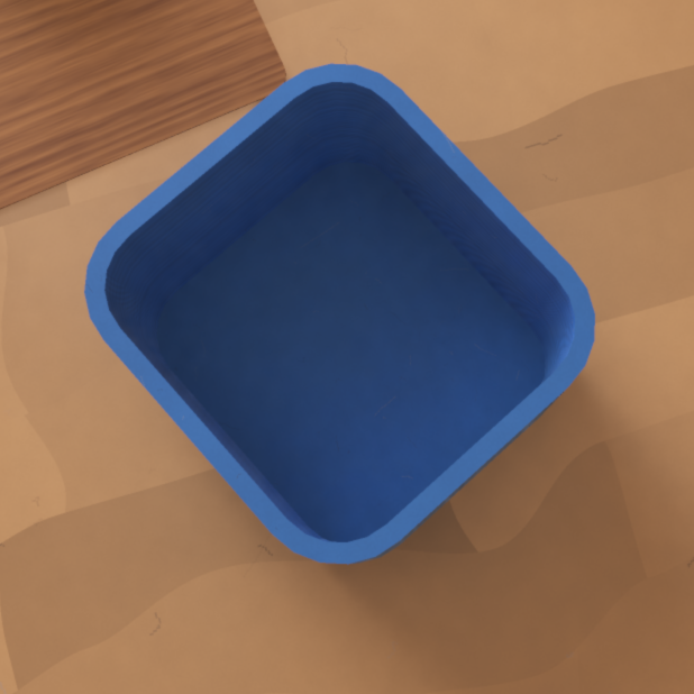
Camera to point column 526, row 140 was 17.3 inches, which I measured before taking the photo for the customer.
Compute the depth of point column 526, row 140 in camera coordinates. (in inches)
It's 17.3 inches away.
